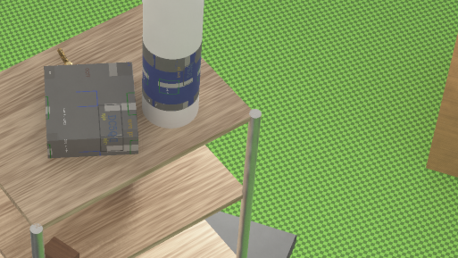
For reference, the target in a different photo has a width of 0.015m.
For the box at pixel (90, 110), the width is 0.14m.
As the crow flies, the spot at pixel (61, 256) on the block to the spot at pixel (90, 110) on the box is 0.25m.
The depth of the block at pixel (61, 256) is 2.47m.
